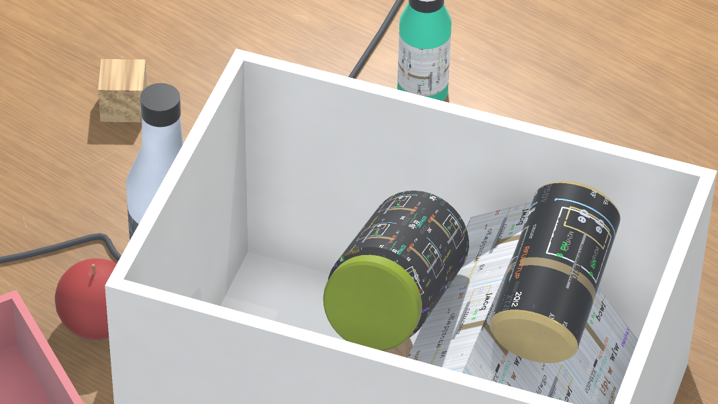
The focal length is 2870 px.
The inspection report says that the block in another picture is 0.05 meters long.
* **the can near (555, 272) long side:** 0.13 meters
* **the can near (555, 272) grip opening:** 0.06 meters
